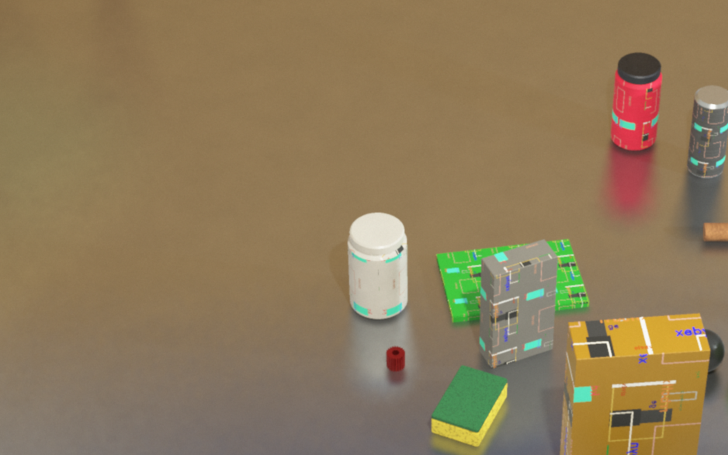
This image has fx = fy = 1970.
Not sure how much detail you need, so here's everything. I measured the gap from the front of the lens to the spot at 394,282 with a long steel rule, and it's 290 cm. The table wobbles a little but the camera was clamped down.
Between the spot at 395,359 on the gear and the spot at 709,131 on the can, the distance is 66 cm.
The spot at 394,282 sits 290 cm from the camera.
